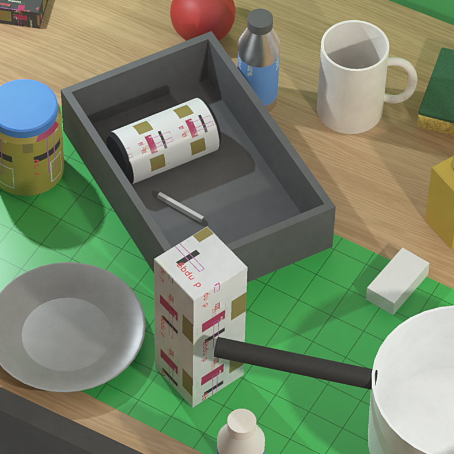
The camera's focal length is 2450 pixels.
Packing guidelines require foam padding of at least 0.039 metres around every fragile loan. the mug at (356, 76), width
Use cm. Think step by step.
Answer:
Depth ≈ 289.0 cm
Opposite edges: (317, 105), (389, 46)
Span in the image = √((389 − 317)² + (105 − 46)²) = 93 px
Real span = depth × span in the image ÷ focal length = 289.0 × 93 ÷ 2450 = 11.0 cm
